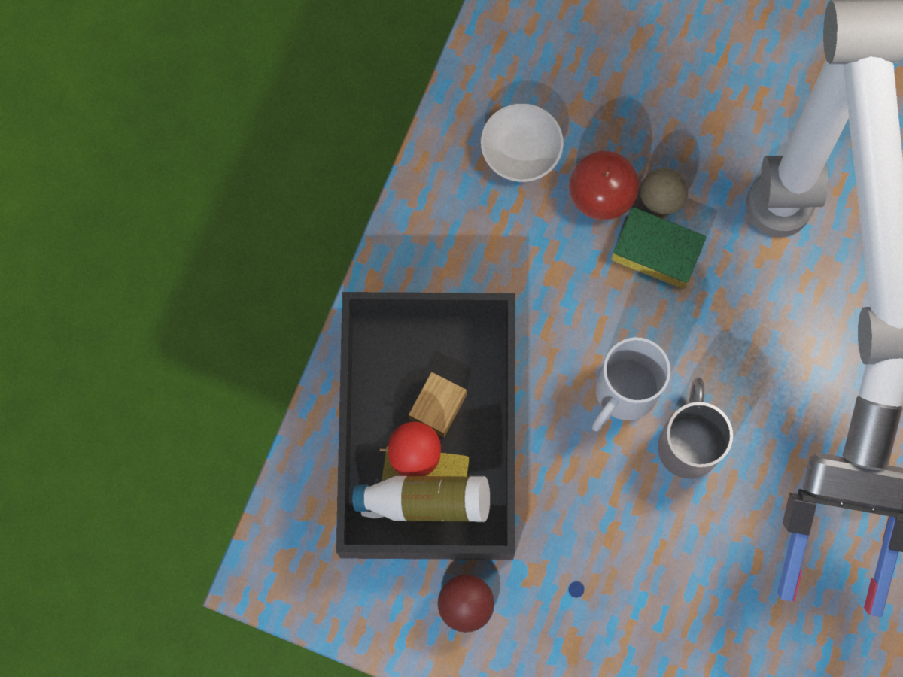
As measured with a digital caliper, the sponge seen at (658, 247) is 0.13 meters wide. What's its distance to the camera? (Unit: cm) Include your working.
True size: about 13.0 cm (from the question)
Opposite edges: (621, 233), (695, 262)
Size in the image = sqrt((695 - 621)^2 + (262 - 233)^2) = 79 px
Focal length: about 1680 px
Distance from the camera = focal length * true size / size in the image = 1680 * 13.0 / 79 = 276.5 cm
